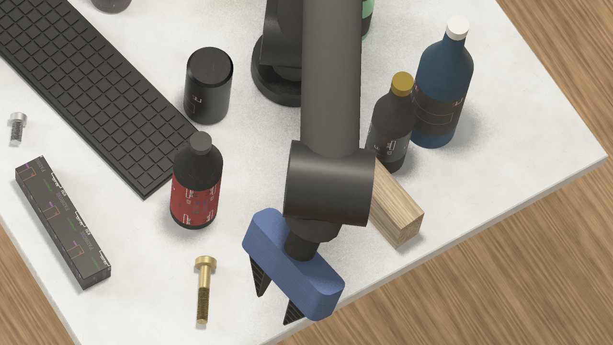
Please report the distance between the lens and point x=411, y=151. 3.67 metres.
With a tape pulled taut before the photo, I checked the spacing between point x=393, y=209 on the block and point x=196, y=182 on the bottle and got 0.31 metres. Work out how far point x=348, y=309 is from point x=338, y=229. 1.29 metres.
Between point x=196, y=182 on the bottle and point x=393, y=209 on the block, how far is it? 0.31 metres.
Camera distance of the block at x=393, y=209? 3.76 metres.
